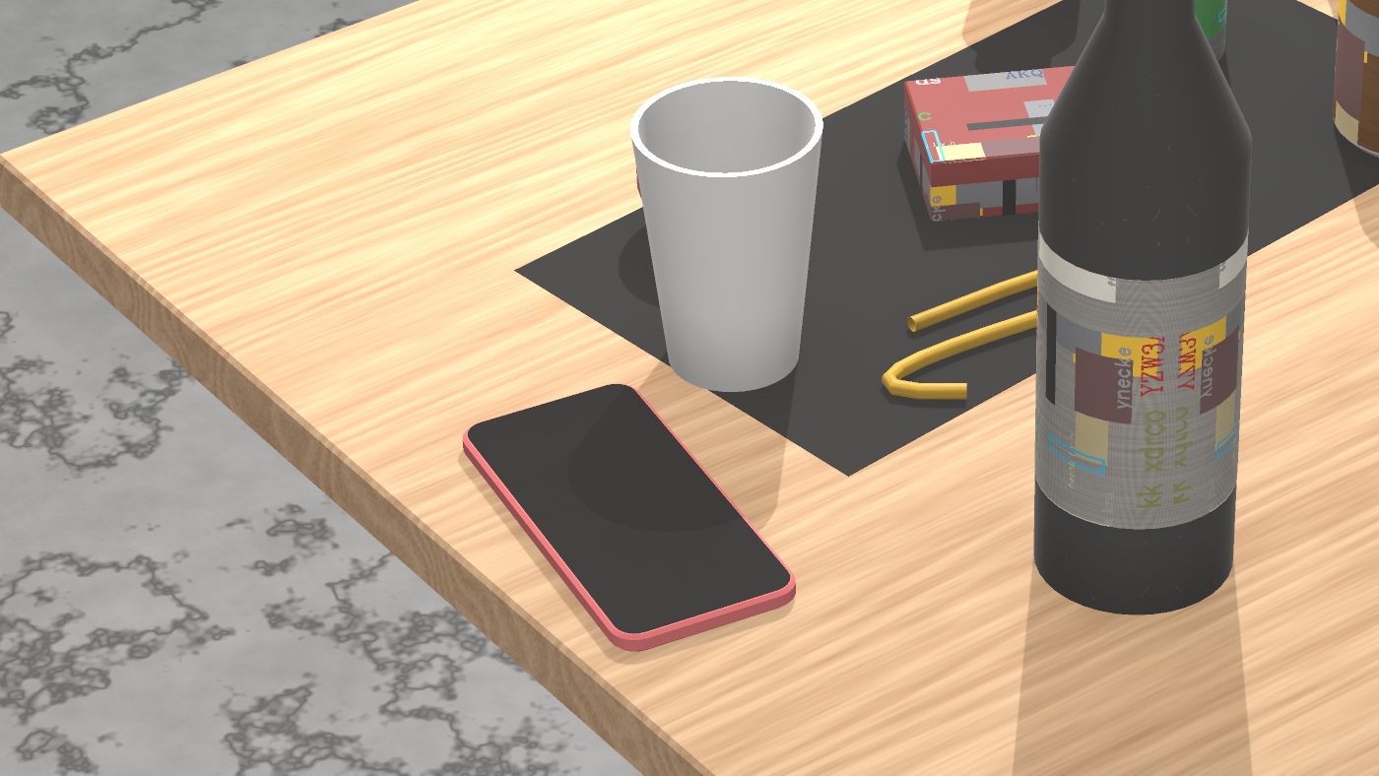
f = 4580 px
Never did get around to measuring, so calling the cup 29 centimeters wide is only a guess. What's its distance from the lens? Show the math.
Actual span ≈ 6.5 cm
Edges: (650, 247), (813, 220)
Apparent span = √((813 − 650)² + (247 − 220)²) = 165 px
Depth = focal length × actual span ÷ apparent span = 4580 × 6.5 ÷ 165 = 180.4 cm
